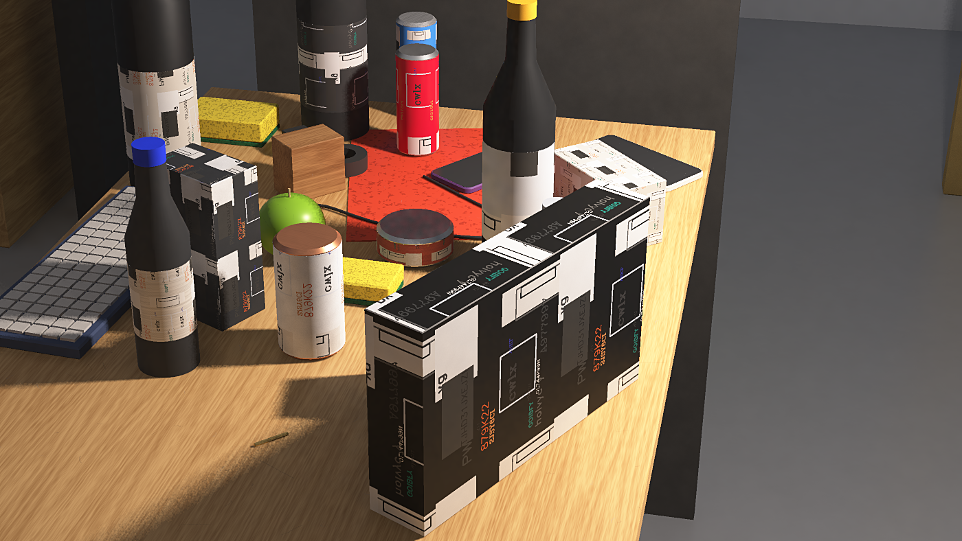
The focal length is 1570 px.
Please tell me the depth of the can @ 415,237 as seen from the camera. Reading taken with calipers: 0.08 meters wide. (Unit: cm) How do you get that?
Actual size = 8.0 cm, as given
Endpoints: (376, 238), (453, 238)
Size in pixels = 453 - 376 = 77 px
Distance from the camera = focal length × actual size / size in pixels = 1570 × 8.0 / 77 = 163.1 cm
